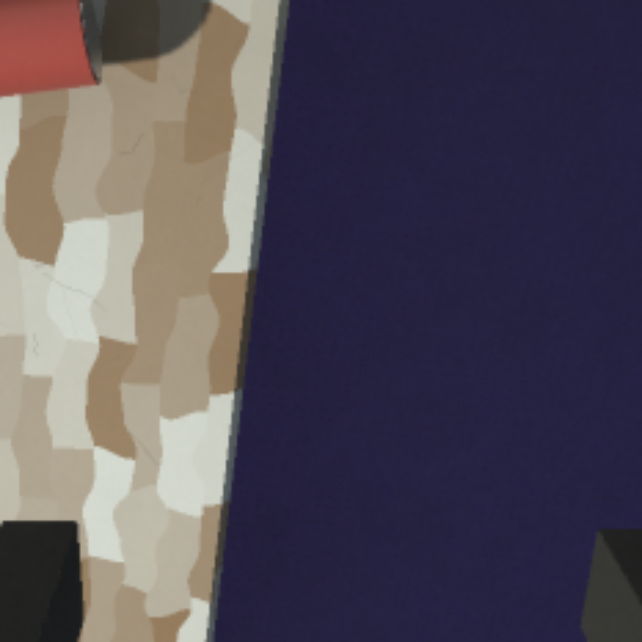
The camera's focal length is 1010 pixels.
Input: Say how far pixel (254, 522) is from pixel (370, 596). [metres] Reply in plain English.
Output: roughly 0.156 m
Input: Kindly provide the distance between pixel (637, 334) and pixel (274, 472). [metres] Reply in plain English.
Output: ~0.37 m
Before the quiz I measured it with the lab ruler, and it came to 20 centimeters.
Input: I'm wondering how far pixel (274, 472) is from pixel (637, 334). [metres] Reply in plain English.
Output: It comes to 0.2 m.
